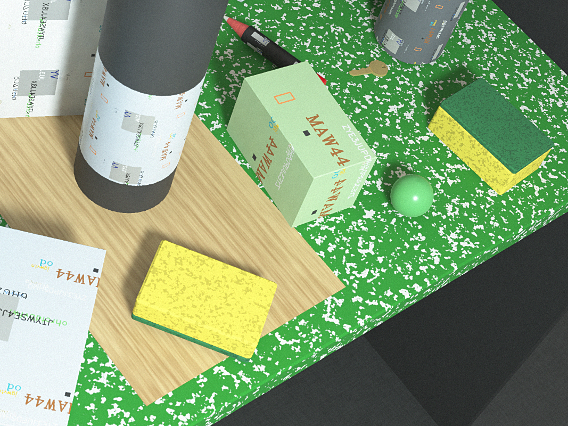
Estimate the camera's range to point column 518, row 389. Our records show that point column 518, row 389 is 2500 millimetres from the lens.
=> 2500 millimetres
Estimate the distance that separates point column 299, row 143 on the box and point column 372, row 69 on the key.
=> 263 millimetres
